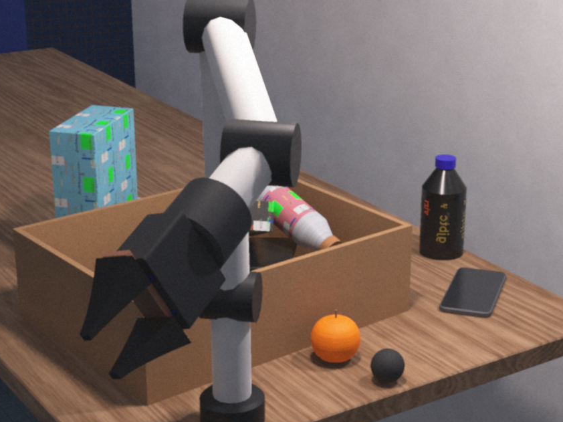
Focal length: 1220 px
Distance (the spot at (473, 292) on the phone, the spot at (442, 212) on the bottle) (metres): 0.15
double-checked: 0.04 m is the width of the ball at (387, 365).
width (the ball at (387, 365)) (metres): 0.04
